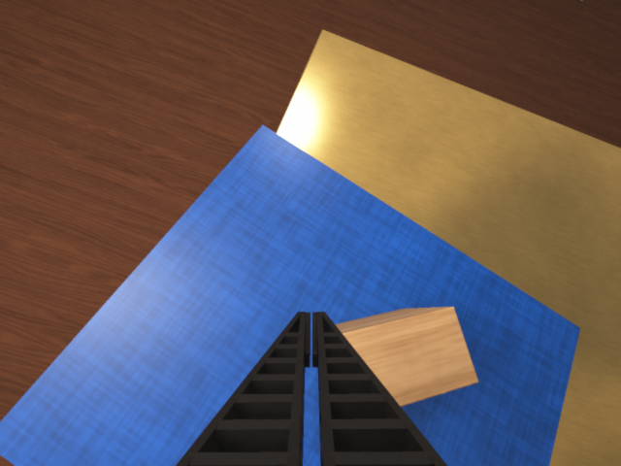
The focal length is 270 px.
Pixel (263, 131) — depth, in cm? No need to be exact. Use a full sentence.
The distance between the lens and pixel (263, 131) is 34 cm.
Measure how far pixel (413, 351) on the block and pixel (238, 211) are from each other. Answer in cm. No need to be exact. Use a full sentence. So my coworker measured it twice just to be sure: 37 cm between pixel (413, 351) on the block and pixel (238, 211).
As the crow flies, pixel (413, 351) on the block to pixel (238, 211) is 37 cm.
